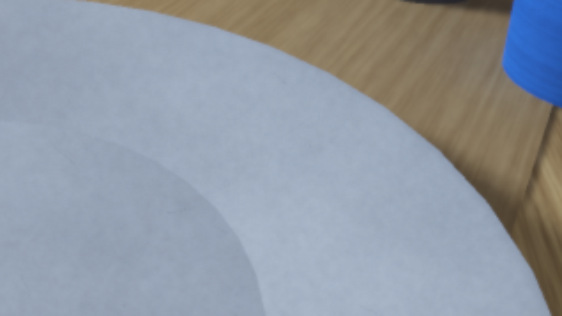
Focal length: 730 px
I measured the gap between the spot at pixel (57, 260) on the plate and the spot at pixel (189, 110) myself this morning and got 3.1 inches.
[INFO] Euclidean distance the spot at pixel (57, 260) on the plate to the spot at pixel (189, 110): 3.1 inches
